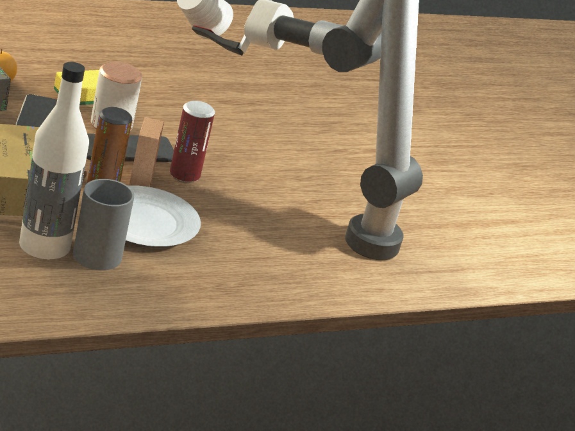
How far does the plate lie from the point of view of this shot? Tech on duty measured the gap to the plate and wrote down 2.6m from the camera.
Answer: 2.6m
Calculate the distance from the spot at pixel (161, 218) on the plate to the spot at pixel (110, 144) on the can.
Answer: 0.17m
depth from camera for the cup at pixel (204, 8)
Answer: 2.76m
